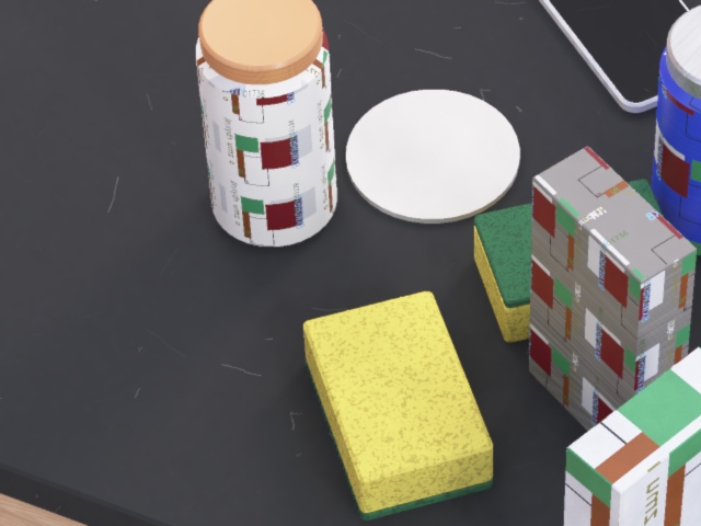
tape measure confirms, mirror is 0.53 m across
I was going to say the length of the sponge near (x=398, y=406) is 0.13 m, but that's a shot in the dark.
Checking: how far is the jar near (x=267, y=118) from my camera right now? 1.62 m
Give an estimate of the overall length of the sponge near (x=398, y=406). 0.12 m
